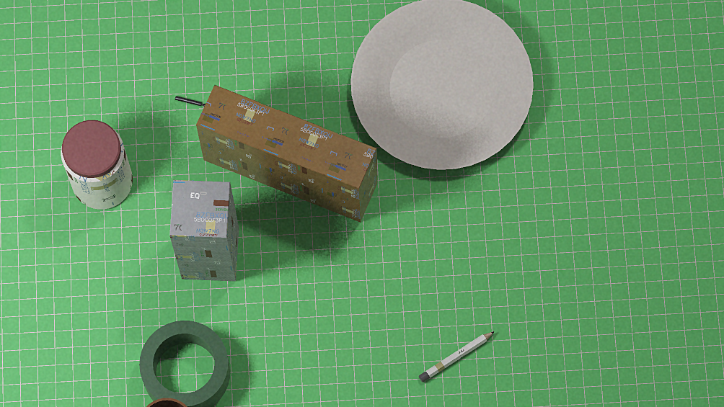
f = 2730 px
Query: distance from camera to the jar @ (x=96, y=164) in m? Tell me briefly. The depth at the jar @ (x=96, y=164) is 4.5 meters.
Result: You said it's 4.5 meters.
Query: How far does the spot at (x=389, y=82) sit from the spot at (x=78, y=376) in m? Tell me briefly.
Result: 0.7 meters
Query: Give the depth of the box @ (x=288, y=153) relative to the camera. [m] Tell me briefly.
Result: It's 4.5 meters away.
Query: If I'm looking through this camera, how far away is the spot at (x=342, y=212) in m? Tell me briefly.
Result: The camera is 4.6 meters from the spot at (x=342, y=212).
